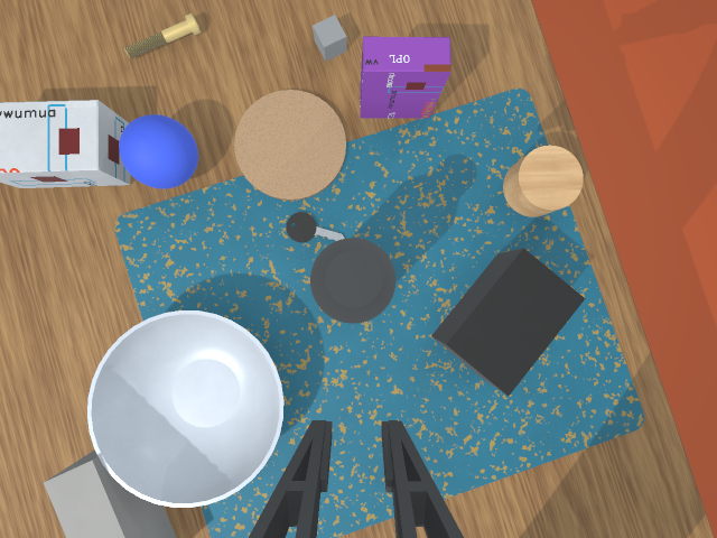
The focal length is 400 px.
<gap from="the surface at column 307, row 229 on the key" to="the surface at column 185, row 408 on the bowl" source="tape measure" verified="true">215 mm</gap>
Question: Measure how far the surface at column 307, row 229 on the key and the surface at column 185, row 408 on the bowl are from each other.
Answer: 215 mm

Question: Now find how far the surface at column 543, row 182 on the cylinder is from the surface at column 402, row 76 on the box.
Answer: around 166 mm

